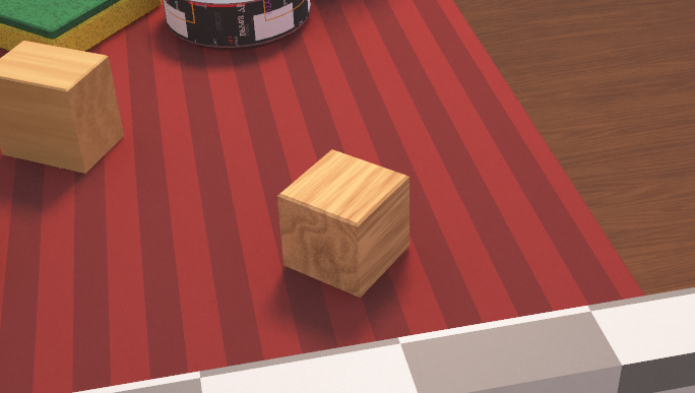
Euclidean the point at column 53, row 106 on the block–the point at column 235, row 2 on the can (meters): 0.133
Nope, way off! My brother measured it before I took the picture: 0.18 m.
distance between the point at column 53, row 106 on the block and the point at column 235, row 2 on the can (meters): 0.18
